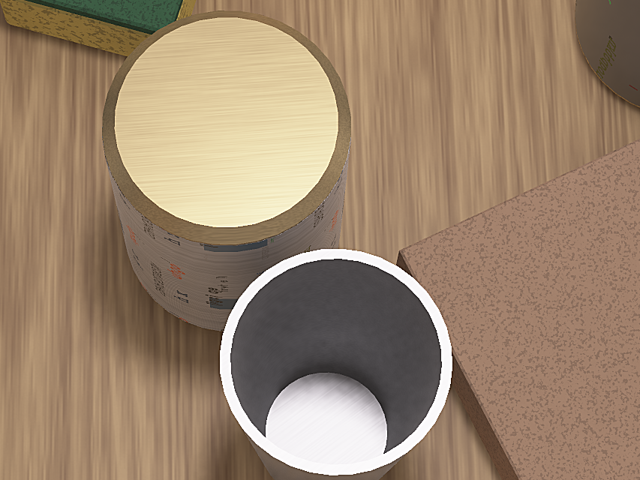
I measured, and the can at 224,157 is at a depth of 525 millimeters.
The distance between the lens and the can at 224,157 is 525 millimeters.
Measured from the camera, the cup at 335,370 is 603 millimeters away.
